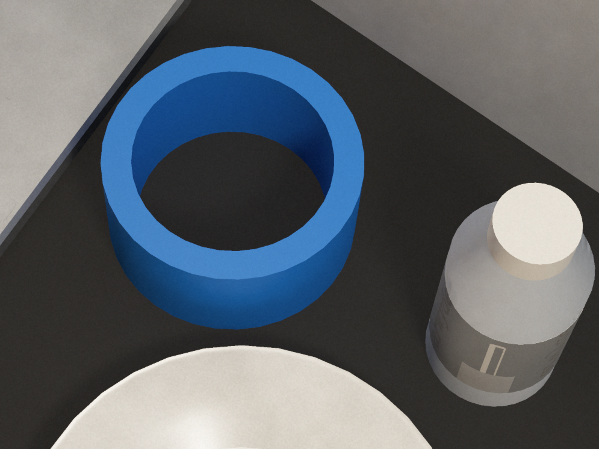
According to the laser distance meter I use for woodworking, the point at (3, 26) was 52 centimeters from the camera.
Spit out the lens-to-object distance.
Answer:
52 centimeters
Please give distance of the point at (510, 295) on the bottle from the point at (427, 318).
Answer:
around 6.9 centimeters
